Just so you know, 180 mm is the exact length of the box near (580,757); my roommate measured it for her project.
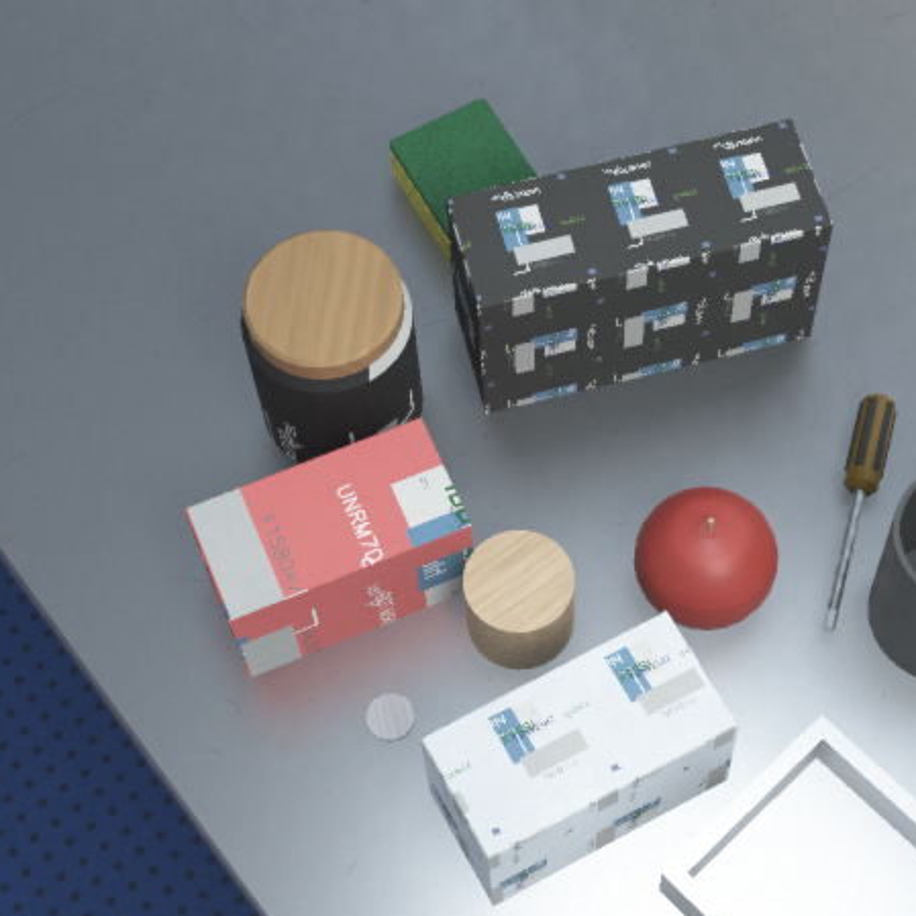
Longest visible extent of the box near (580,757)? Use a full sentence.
Along its longest axis, the box near (580,757) measures 180 mm.

